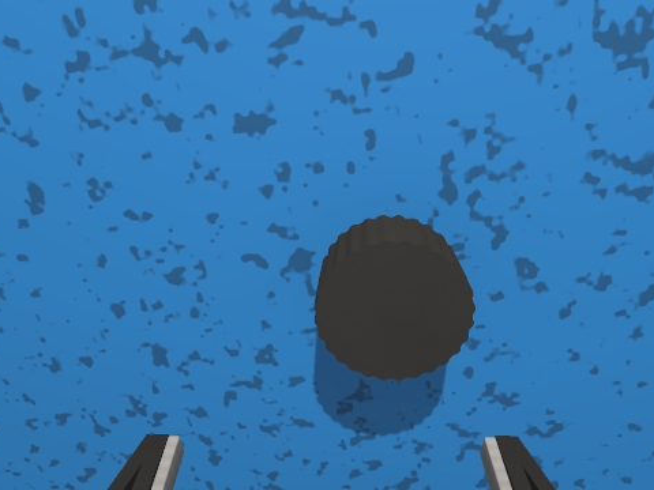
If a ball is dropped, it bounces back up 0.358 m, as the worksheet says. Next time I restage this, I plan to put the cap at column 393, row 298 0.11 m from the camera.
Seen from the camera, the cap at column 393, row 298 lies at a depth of 0.132 m.
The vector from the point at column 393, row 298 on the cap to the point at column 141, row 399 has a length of 0.115 m.
